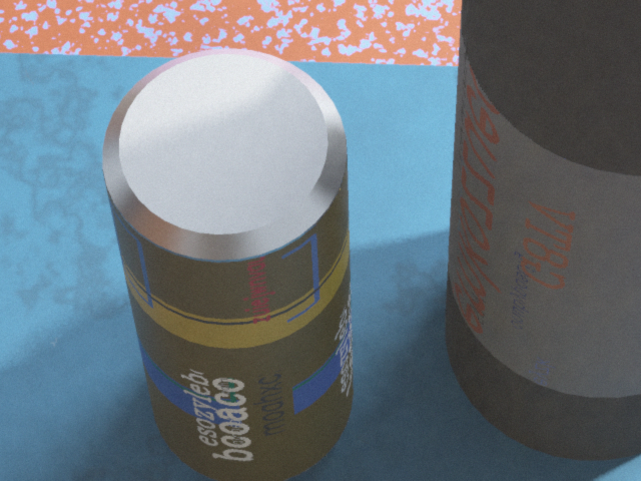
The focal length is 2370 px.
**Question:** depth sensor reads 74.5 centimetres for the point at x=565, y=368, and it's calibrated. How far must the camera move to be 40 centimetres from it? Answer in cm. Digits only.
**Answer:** 34.5

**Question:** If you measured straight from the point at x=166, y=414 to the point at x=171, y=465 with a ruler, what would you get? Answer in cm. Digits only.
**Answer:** 3.9

